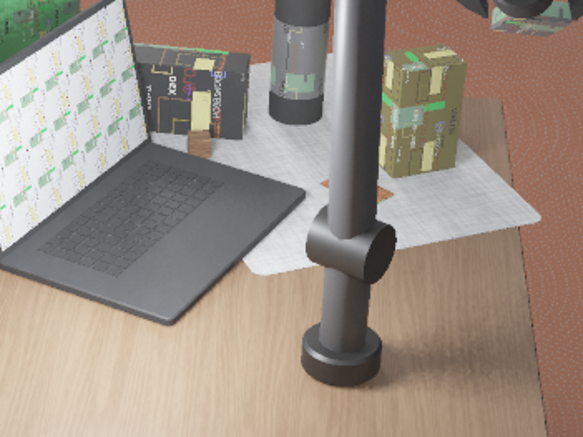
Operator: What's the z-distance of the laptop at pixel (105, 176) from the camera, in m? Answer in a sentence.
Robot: I'd estimate 2.45 metres.
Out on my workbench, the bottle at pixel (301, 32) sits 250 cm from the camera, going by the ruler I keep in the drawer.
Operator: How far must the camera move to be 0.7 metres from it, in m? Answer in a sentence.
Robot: That would be 1.8 metres.
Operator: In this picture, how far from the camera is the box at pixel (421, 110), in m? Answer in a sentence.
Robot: It's 2.42 metres away.
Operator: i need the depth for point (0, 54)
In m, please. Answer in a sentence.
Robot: It's 2.49 metres away.
